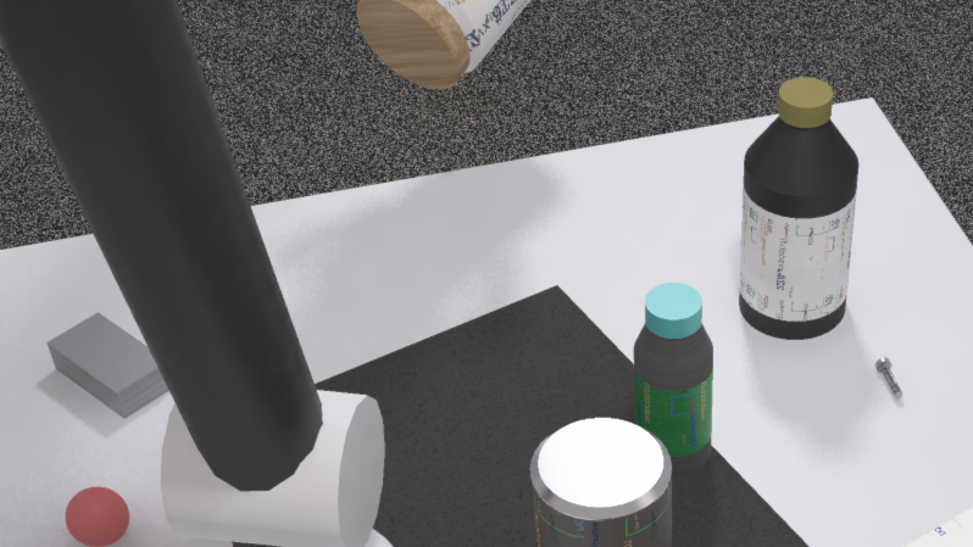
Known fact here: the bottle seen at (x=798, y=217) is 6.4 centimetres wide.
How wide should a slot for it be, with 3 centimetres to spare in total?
9.4 centimetres
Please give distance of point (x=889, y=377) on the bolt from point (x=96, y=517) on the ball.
approximately 45 centimetres
